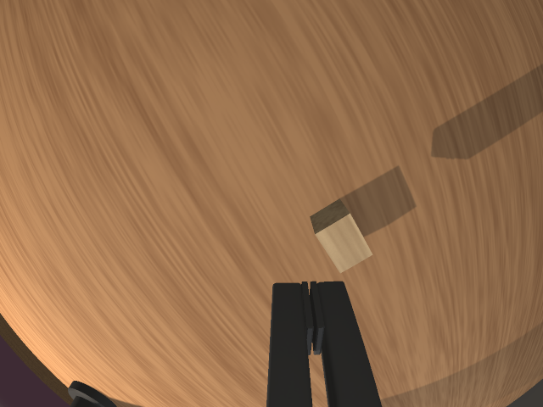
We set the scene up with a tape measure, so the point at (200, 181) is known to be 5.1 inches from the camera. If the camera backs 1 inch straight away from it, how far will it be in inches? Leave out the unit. 6.1
